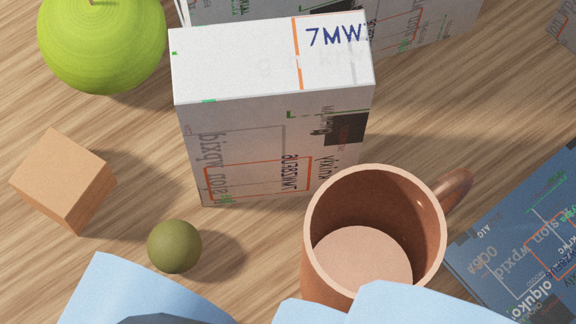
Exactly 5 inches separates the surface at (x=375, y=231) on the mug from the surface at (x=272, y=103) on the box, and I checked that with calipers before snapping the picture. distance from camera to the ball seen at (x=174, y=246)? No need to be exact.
17 inches

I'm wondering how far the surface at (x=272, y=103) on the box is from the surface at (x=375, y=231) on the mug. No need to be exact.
5 inches

